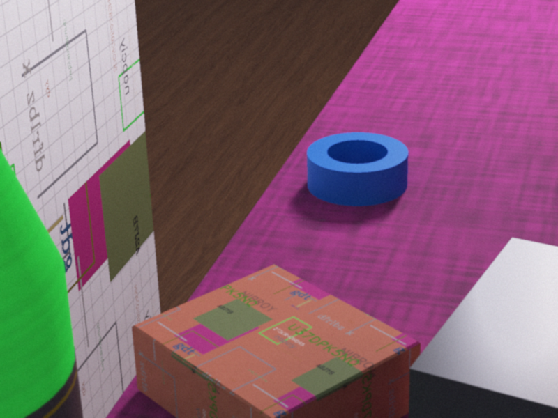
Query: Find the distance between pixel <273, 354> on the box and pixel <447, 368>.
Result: 116 mm
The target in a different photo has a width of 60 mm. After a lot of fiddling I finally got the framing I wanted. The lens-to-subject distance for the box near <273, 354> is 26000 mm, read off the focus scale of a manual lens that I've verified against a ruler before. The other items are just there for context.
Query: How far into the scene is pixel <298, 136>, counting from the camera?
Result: 3017 mm
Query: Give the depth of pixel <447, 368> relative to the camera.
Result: 330 mm
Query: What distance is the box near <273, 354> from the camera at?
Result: 26000 mm can't be right. It looks like about 434 mm.
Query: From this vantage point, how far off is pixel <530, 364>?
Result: 330 mm
